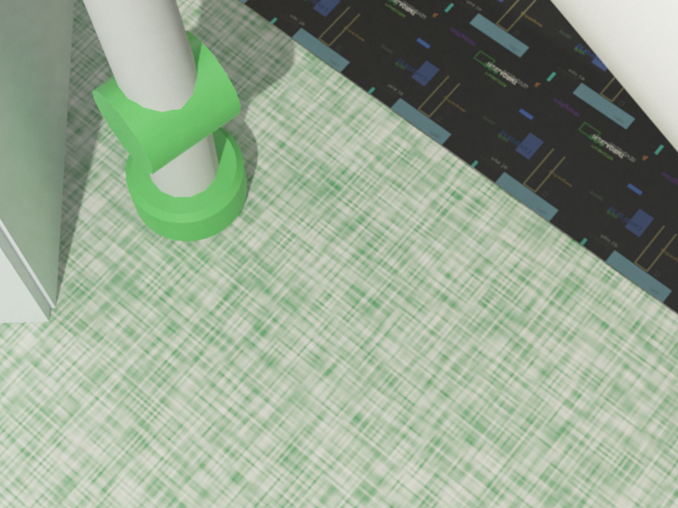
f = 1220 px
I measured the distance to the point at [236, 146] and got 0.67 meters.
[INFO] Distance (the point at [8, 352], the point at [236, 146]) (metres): 0.167
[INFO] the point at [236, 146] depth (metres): 0.67
